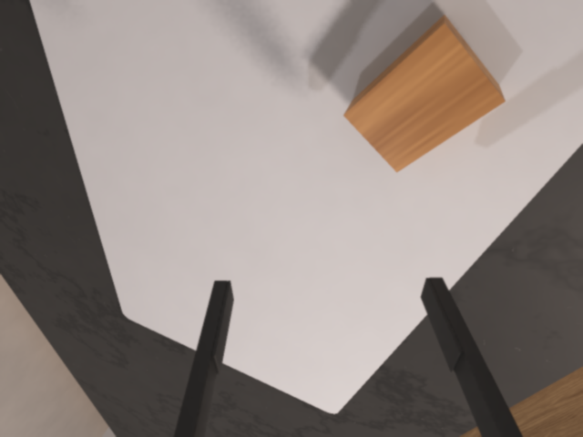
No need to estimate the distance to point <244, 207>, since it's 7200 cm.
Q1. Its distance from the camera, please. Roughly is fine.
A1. Roughly 23 cm. The 7200 cm figure must have the wrong number or unit.

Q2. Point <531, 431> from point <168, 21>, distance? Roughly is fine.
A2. Approximately 223 cm

